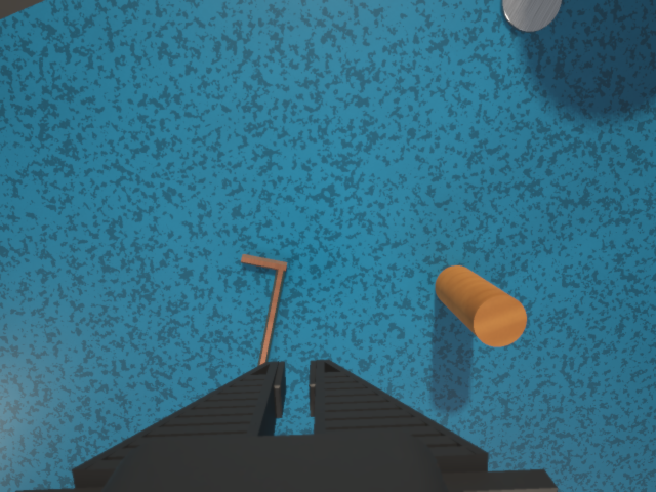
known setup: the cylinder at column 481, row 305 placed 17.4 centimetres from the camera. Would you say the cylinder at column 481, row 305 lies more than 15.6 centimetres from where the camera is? Yes.
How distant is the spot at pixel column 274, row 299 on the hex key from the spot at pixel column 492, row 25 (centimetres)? 17.9
